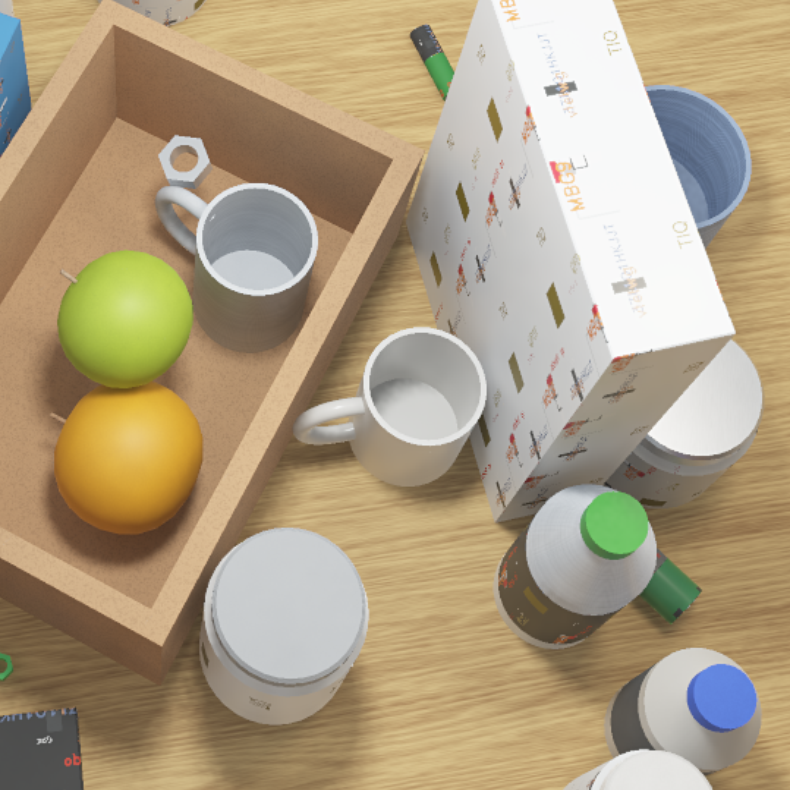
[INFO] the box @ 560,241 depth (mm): 790
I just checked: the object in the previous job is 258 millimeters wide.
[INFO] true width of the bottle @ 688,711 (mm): 52
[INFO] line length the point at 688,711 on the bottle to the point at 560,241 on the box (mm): 253
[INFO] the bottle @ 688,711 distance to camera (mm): 862
